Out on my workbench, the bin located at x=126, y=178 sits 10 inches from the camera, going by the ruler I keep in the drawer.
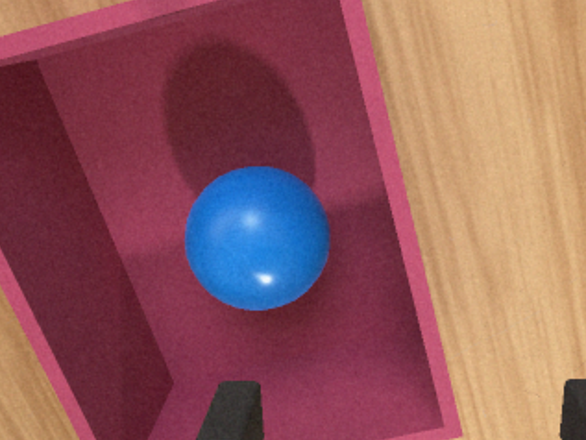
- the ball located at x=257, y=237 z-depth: 7.9 inches
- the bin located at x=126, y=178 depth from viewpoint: 10 inches
